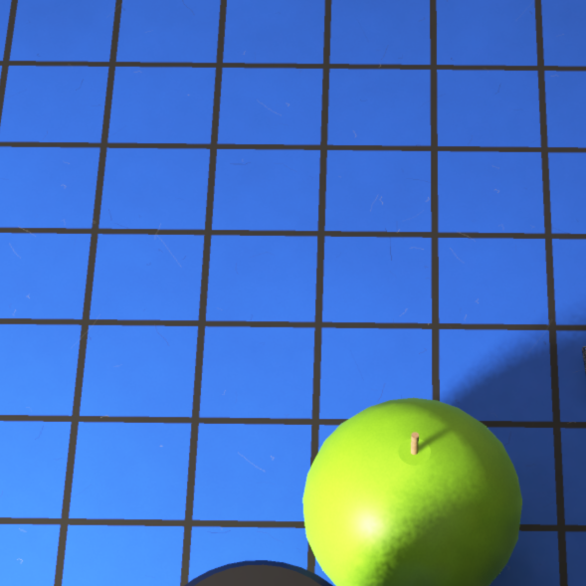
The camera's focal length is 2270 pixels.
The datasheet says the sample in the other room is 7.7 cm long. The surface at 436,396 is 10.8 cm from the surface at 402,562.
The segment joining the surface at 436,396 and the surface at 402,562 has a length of 10.8 cm.
